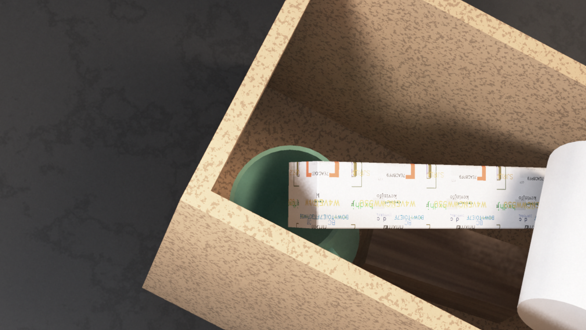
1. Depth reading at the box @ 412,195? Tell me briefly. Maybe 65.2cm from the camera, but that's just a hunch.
The box @ 412,195 is at a depth of 76cm.
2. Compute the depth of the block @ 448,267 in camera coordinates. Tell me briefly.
The distance from the camera to the block @ 448,267 is 88.8cm.
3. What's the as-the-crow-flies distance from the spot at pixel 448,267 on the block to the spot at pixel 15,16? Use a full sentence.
The direct distance between the spot at pixel 448,267 on the block and the spot at pixel 15,16 works out to 37.8cm.
